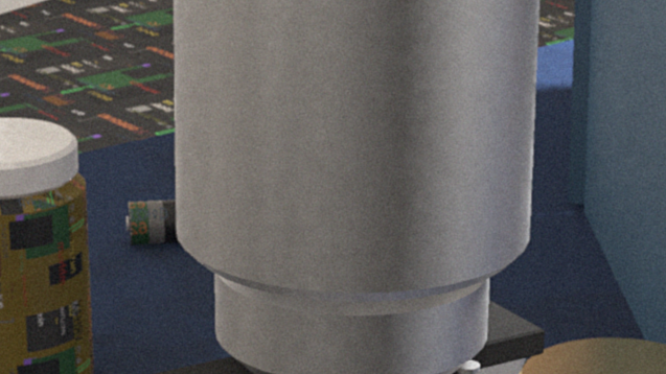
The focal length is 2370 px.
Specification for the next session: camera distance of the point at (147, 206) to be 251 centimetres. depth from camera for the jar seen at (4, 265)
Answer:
95 centimetres
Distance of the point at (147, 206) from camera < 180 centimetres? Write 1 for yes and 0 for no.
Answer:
1
